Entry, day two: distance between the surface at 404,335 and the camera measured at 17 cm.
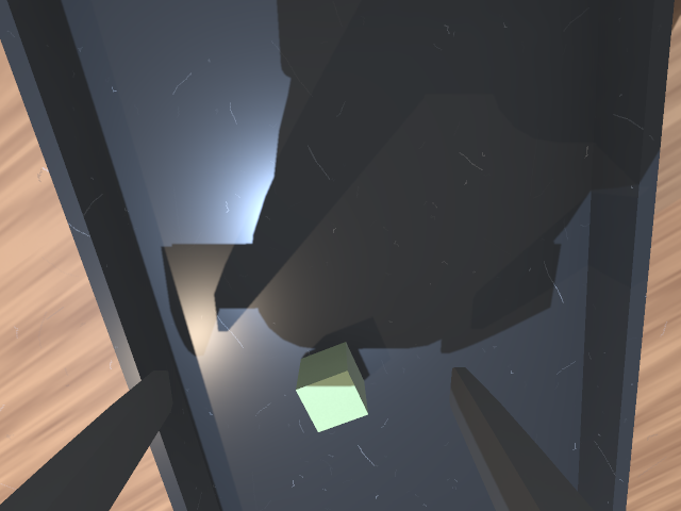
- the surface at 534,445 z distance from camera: 9.9 cm
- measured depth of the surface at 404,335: 17 cm
